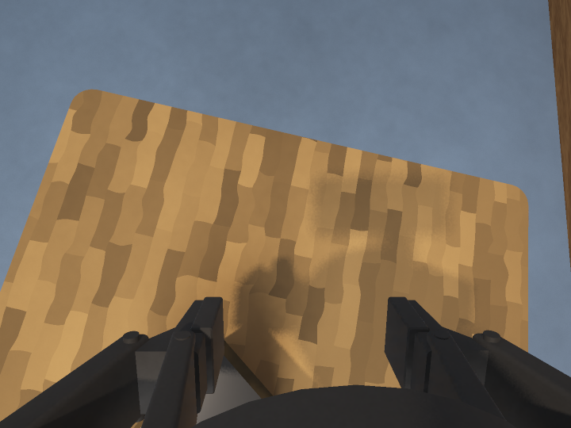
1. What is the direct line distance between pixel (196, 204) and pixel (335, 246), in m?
about 0.126m
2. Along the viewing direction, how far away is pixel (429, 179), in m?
about 0.366m
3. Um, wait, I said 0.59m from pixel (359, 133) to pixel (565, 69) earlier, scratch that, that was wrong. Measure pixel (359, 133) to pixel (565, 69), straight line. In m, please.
about 0.563m
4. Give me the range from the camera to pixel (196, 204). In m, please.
about 0.328m
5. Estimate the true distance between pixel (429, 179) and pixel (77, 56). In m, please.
about 0.346m
